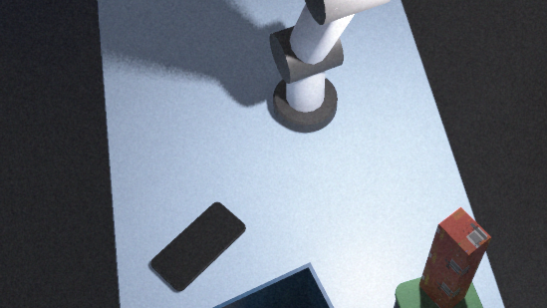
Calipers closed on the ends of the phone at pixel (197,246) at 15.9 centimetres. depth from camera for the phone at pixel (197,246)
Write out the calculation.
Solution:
True size ~ 15.9 cm (given)
Edges: (163, 278), (232, 213)
Size in pixels = sqrt((232 - 163)**2 + (278 - 213)**2) = 95 px
Focal length ~ 860 px
Depth = focal length * true size / size in pixels = 860 * 15.9 / 95 = 143.9 cm
